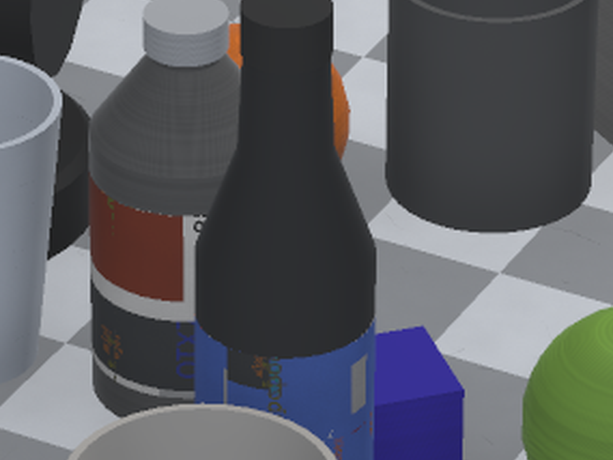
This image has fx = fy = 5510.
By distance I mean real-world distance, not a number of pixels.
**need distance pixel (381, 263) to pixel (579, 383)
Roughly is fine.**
0.2 metres

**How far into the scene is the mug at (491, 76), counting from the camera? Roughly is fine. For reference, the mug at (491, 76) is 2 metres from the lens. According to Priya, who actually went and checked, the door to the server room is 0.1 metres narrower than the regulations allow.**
2 metres

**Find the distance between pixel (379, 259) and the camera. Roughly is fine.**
2 metres

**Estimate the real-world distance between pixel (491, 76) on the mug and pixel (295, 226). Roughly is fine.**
0.3 metres

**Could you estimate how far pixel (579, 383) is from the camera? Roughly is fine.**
1.8 metres

